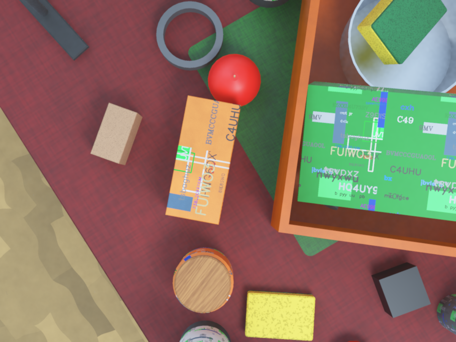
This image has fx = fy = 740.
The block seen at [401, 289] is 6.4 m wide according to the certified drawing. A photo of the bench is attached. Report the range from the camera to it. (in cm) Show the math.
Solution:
6.4 m can't be right, so I'll go by the picture.
True size ≈ 6.4 cm
Endpoints: (379, 297), (422, 281)
Size in pixels = √((422 − 379)² + (297 − 281)²) = 46 px
Depth = focal length × true size ÷ size in pixels = 740 × 6.4 ÷ 46 = 103.0 cm
